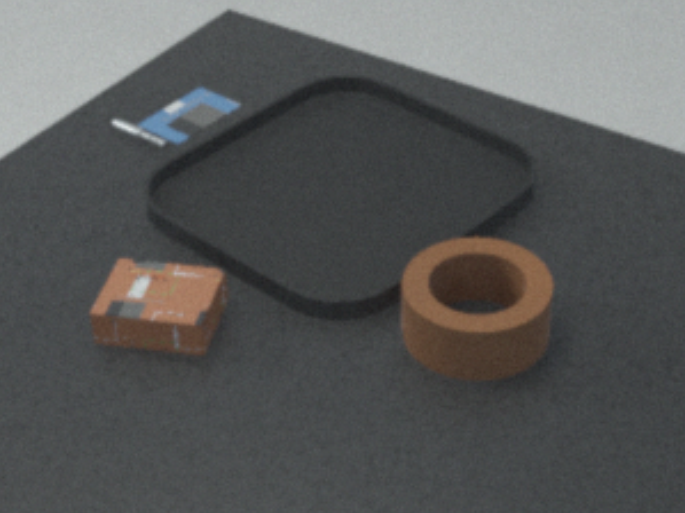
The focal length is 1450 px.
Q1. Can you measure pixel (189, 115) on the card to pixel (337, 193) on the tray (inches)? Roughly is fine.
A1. Approximately 8 inches.

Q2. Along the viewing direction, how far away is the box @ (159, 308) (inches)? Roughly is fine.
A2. The box @ (159, 308) sits about 44 inches away.

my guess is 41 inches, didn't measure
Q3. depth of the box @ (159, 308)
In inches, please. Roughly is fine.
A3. Roughly 44 inches.

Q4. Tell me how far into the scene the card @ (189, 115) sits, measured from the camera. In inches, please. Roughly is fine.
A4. About 55 inches from the camera.

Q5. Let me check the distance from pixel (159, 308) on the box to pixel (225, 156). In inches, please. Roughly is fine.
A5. ~10 inches

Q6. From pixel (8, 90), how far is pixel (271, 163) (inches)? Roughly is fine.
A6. approx 79 inches

